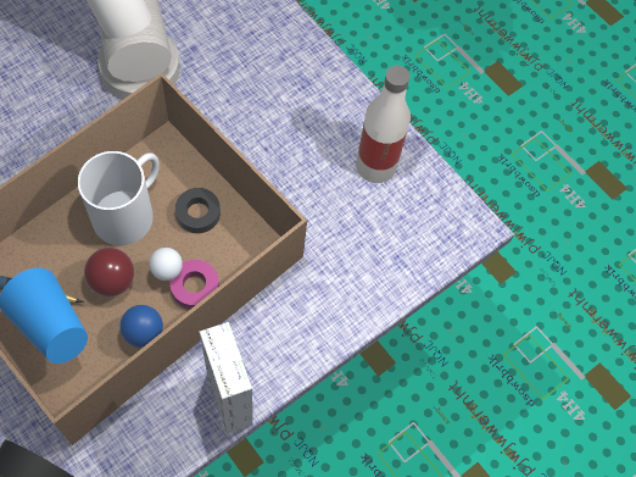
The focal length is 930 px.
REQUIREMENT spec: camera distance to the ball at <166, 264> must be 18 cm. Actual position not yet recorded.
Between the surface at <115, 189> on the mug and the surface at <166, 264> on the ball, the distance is 17 cm.
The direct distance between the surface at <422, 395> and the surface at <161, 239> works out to 87 cm.
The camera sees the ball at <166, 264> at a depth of 122 cm.
